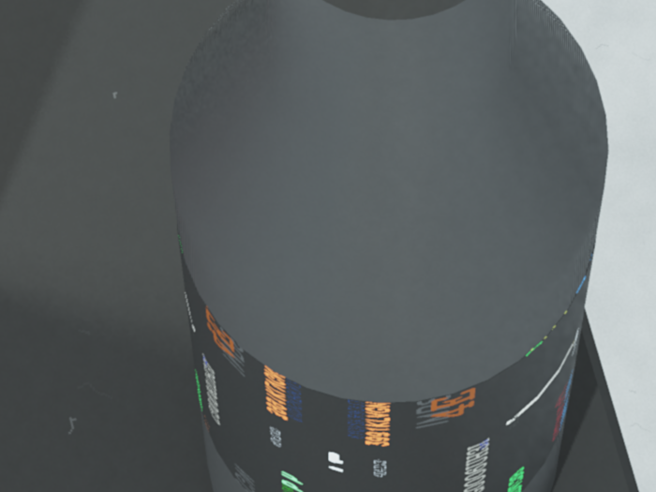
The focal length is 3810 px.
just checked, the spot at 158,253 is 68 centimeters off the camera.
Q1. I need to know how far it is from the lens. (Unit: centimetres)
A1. 68

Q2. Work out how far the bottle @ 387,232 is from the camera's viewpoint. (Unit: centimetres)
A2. 50.5

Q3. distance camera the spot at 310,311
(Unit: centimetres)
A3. 52.1

